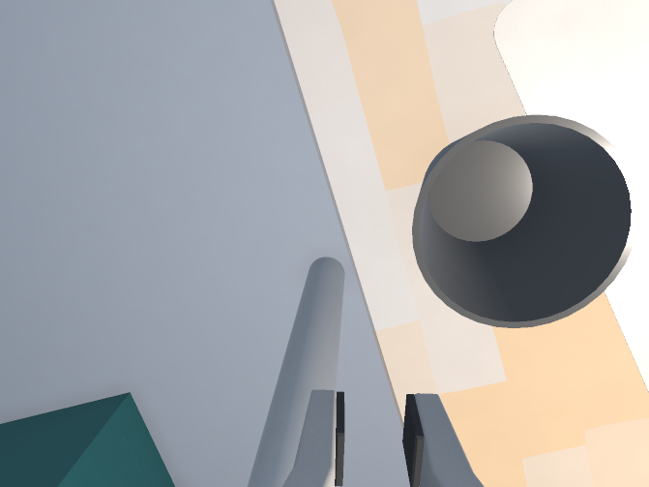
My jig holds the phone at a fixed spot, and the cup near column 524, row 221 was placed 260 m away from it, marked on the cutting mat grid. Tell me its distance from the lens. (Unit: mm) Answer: Roughly 263 mm. The 260 m figure must have the wrong number or unit.
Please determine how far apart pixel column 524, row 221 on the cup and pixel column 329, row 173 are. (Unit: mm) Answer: Close to 110 mm.
